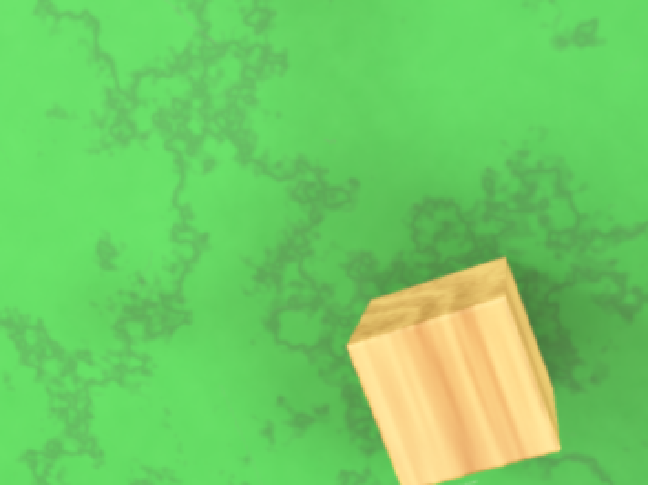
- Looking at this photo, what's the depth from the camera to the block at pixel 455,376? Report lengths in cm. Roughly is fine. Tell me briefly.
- 17 cm, roughly.
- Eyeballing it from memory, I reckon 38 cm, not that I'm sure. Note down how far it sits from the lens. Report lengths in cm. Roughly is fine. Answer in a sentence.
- That's 17 cm.
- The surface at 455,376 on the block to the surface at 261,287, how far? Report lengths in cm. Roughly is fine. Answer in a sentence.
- That's roughly 6 cm.
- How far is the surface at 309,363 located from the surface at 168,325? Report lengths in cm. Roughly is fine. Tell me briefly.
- 4 cm
